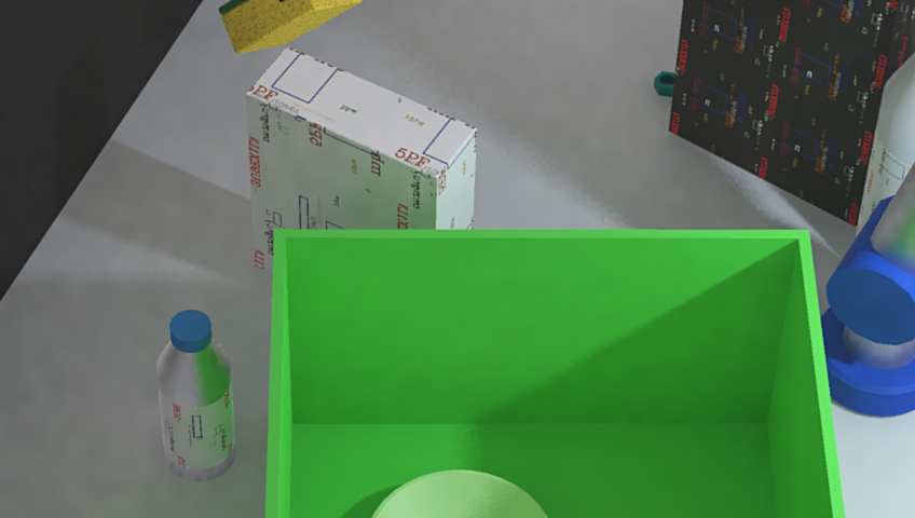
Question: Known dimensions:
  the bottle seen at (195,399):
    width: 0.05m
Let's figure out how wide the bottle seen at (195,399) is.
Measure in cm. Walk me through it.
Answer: Physical size = 5.0 cm (as stated)
There's nothing to calculate: the width is 5.0 cm.
